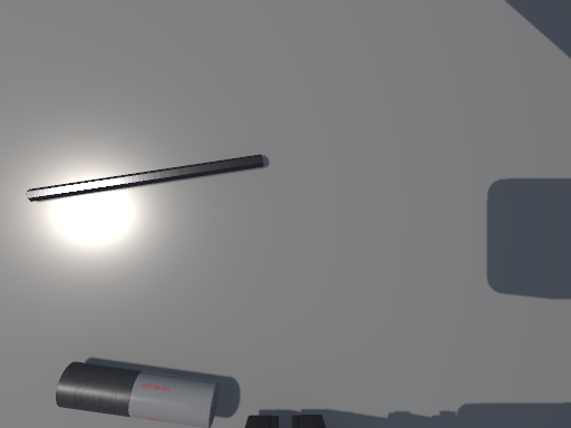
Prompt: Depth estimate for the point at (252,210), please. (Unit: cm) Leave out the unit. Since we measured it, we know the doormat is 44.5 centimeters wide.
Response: 14.4

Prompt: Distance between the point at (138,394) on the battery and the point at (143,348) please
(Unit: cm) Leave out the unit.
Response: 1.7

